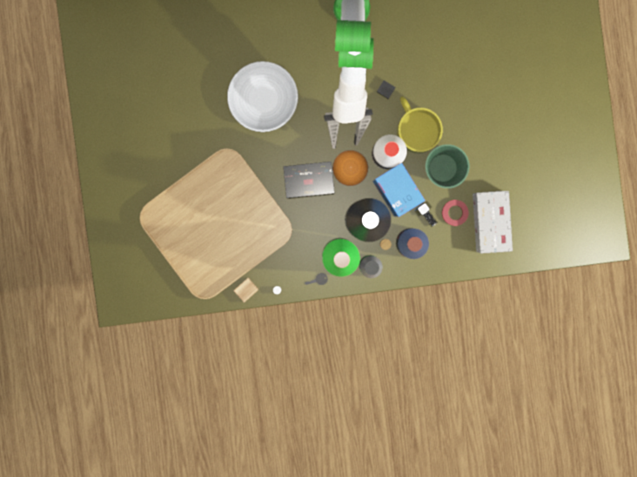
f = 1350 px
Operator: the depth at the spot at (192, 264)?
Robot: Approximately 10 feet.
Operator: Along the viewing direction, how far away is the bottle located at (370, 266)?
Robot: The depth is 9 feet.
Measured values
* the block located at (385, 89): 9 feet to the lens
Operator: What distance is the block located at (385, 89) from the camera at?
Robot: It's 9 feet away.
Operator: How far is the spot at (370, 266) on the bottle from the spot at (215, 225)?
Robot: Straight line: 1 foot.
